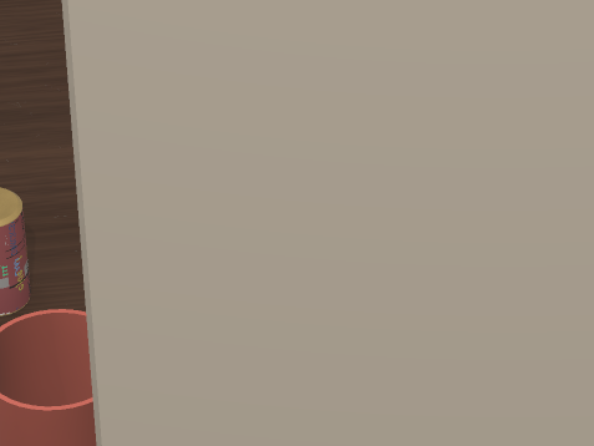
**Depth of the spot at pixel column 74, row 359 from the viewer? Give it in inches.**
62.2

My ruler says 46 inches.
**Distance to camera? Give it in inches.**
46

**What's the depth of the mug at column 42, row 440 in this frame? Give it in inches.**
44

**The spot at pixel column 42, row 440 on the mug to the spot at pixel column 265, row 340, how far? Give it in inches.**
14.4

